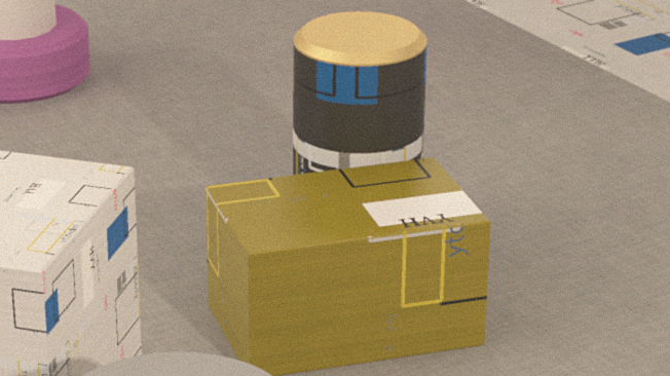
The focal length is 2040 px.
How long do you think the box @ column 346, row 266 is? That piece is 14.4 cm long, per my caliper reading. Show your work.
Real size = 14.4 cm (given)
So the length is 14.4 cm.
